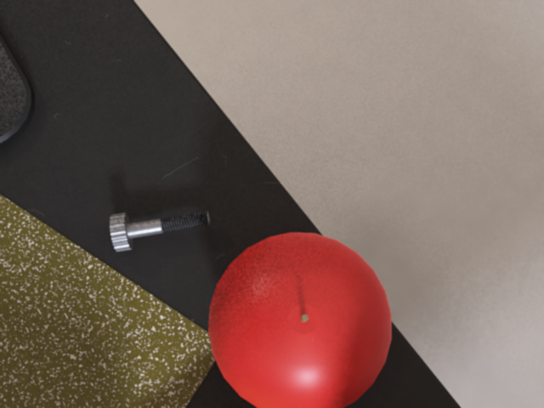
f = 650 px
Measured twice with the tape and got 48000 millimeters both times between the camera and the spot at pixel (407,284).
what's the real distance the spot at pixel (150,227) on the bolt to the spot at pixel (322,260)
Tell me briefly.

approx 102 millimeters

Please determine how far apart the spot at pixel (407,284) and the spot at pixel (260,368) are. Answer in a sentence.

My estimate is 963 millimeters.

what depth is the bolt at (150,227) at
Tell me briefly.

Roughly 328 millimeters from the viewpoint.

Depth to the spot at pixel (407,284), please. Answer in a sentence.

Roughly 1184 millimeters. The 48000 millimeters figure must have the wrong number or unit.

